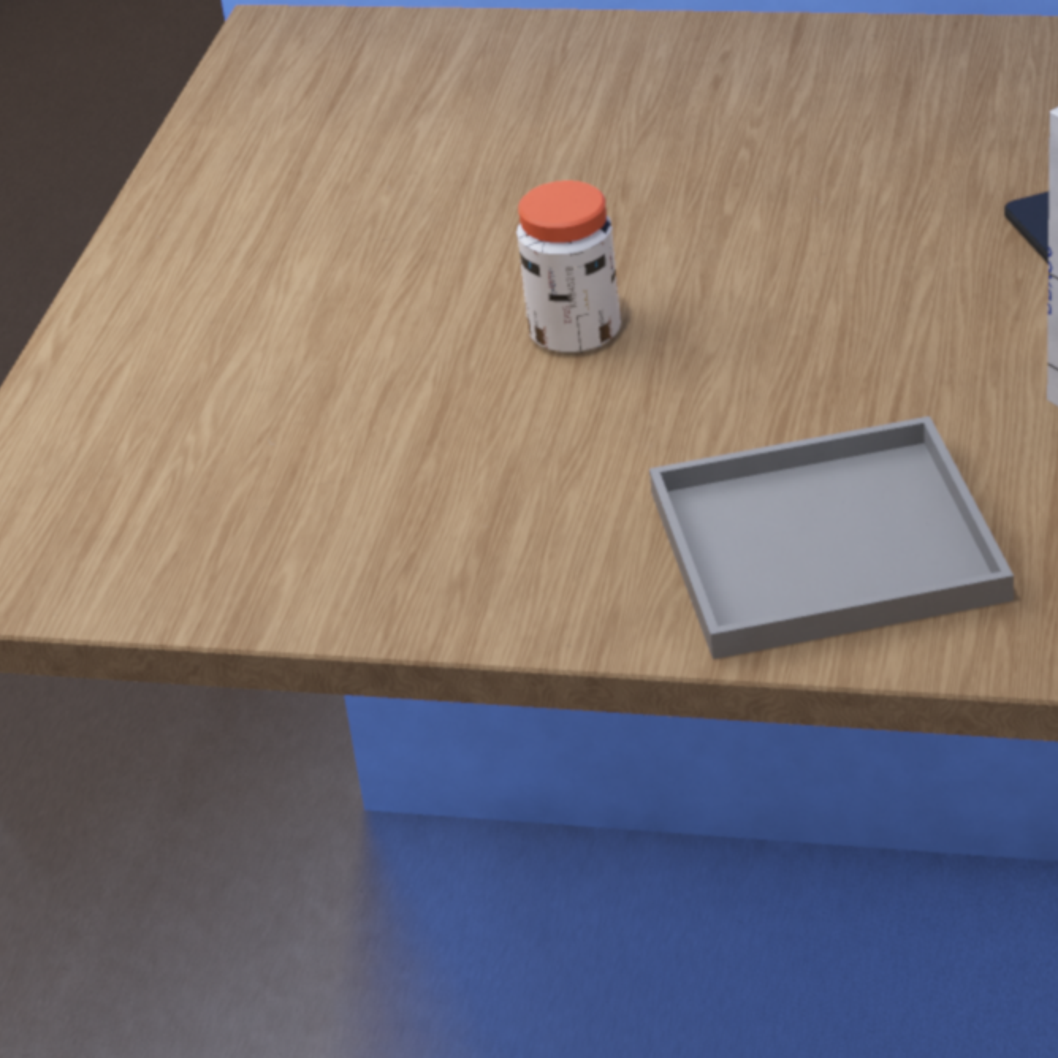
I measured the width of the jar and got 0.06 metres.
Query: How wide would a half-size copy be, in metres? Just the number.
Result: 0.03
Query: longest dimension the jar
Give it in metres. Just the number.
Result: 0.11
